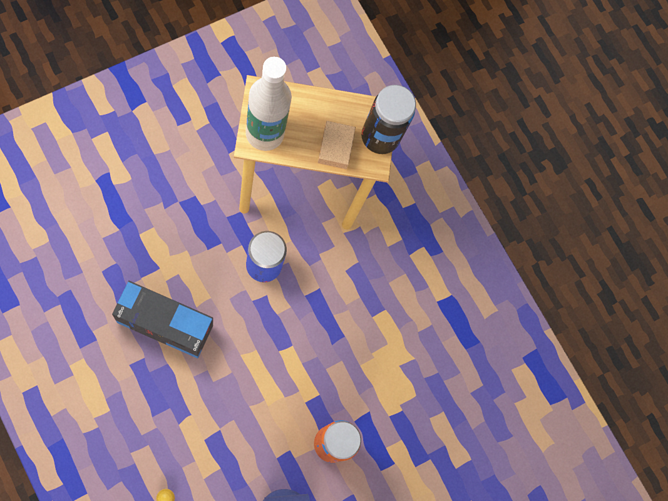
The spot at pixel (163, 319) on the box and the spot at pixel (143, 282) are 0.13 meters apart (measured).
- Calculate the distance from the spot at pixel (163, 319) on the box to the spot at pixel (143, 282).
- 0.13 meters
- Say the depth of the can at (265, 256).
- 1.58 meters
